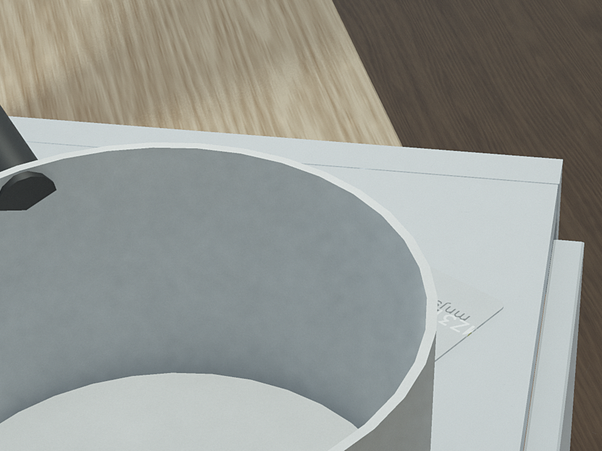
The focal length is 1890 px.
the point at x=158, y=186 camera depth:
60.7 cm
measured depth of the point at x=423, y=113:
263.4 cm
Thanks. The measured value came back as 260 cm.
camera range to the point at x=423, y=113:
260 cm
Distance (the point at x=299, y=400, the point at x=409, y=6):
226.2 cm
